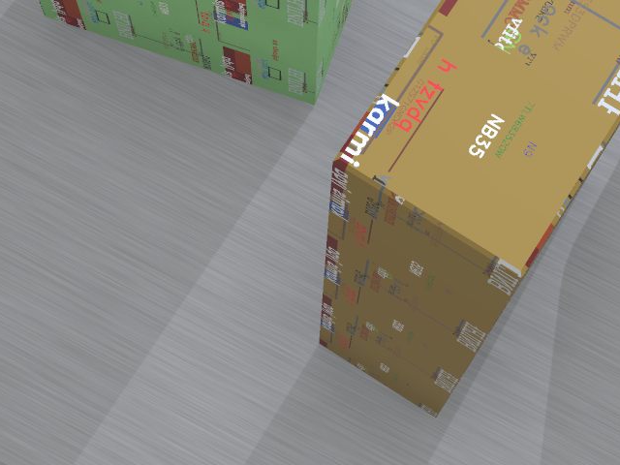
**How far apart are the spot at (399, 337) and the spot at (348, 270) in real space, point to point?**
Just about 3.6 cm.

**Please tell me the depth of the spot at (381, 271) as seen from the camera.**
About 33 cm.

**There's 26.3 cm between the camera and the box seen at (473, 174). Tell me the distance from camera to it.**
I'll go with the given 26.3 cm.

